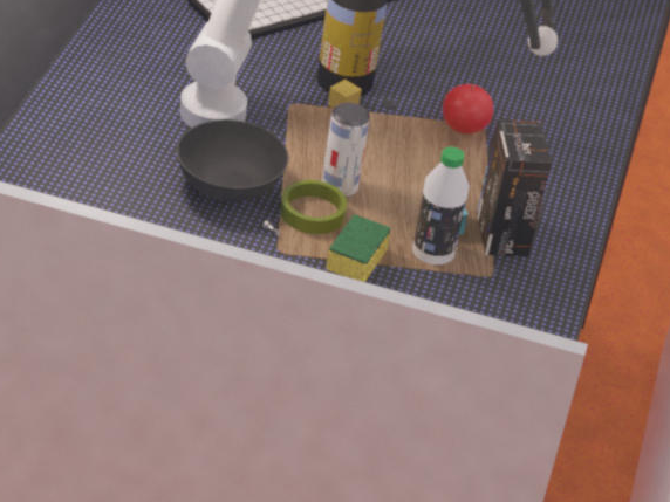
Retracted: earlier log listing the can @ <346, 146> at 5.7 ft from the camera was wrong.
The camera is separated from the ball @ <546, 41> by 8.3 ft.
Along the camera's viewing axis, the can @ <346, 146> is 8.5 ft out.
